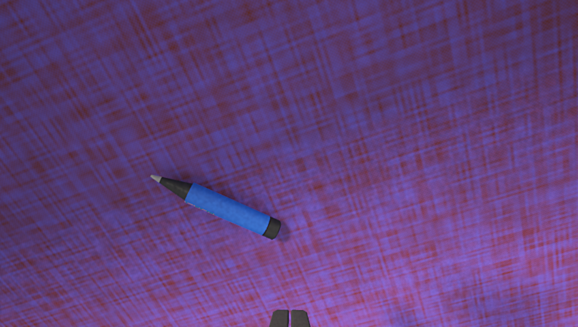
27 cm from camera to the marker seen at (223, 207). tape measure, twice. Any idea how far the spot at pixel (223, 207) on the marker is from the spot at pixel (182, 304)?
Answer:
13.2 cm.
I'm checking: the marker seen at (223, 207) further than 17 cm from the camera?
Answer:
Yes.
